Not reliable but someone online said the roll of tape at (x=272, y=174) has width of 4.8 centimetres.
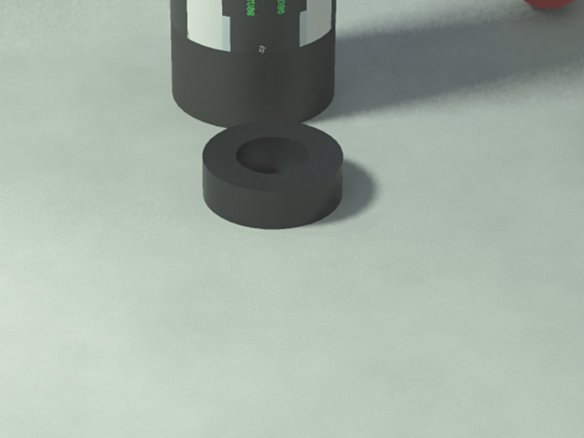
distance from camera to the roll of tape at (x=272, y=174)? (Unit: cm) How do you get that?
Physical size: about 6.0 cm
Endpoints: (202, 175), (342, 175)
Size in pixels = 342 - 202 = 140 px
Focal length: about 2570 px
Distance = focal length * physical size / size in pixels = 2570 * 6.0 / 140 = 110.1 cm
